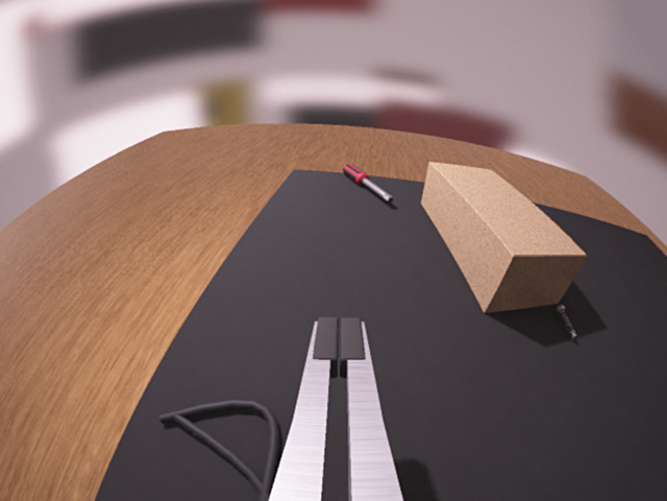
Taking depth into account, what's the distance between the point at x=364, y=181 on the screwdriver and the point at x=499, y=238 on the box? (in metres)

0.214 meters.

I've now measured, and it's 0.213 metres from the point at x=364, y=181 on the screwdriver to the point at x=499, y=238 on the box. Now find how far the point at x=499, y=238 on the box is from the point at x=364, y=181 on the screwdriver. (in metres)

0.213 meters.

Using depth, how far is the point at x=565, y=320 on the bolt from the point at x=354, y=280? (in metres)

0.187 meters.

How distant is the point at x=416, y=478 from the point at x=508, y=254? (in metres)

0.146 meters.

